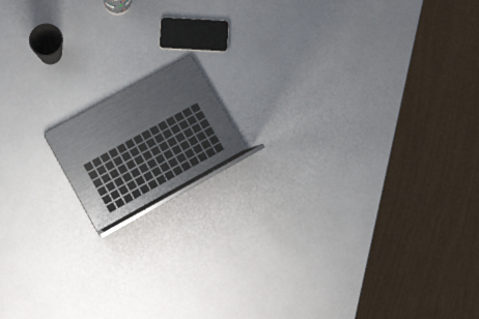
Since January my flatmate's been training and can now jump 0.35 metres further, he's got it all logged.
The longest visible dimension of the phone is 0.14 metres.
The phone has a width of 0.07 metres.
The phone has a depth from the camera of 2.68 metres.
